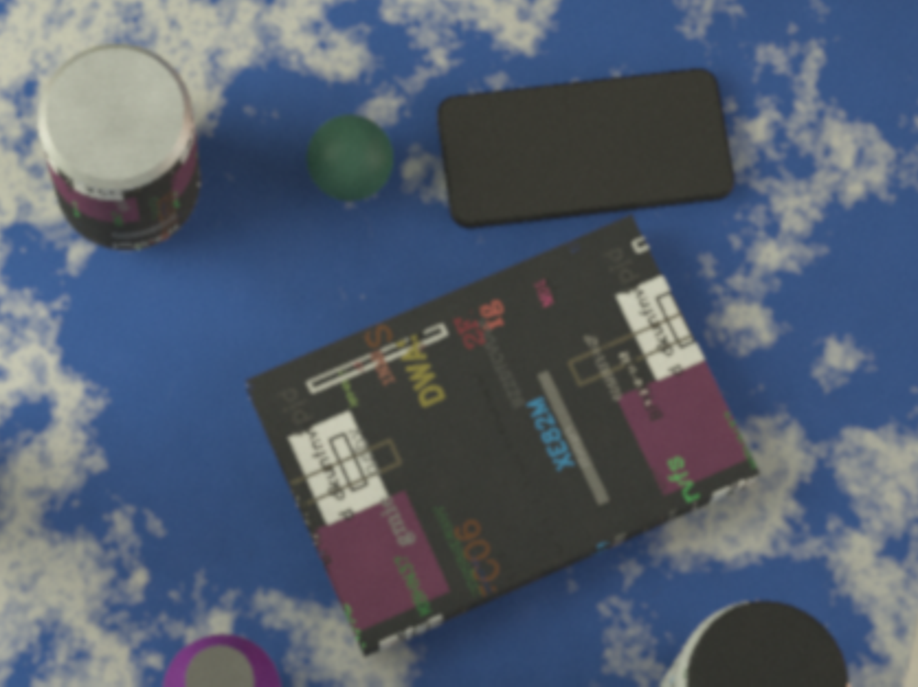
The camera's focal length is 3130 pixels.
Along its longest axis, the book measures 0.21 metres.
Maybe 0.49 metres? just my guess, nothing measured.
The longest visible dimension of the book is 0.21 metres.
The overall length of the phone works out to 0.14 metres.
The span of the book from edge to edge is 0.15 metres.
